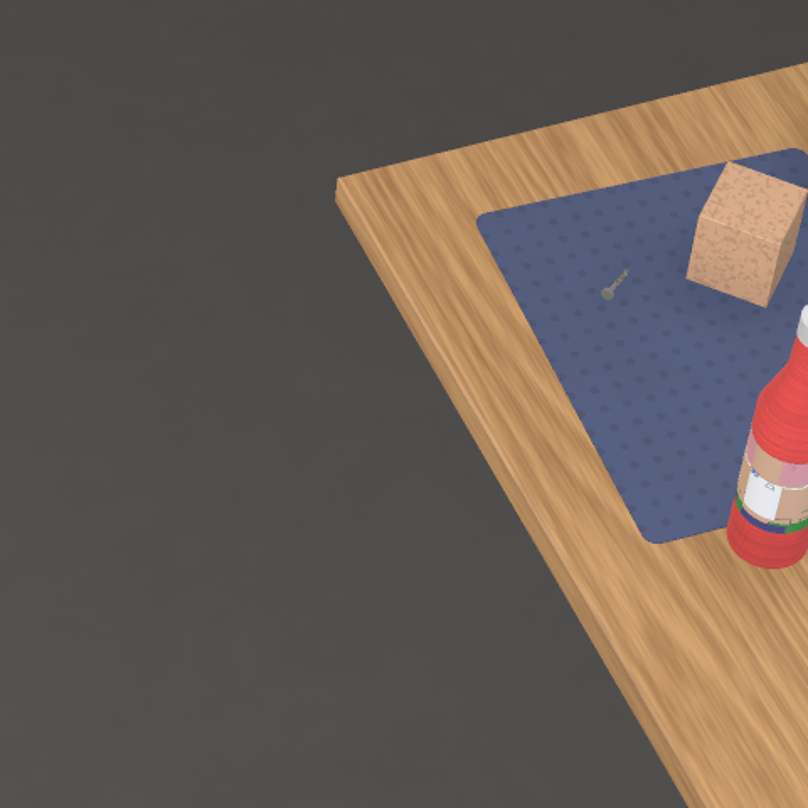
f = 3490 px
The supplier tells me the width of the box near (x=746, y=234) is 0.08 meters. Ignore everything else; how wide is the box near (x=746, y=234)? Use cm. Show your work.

True size = 8.0 cm (your figure)
So the width is 8.0 cm.
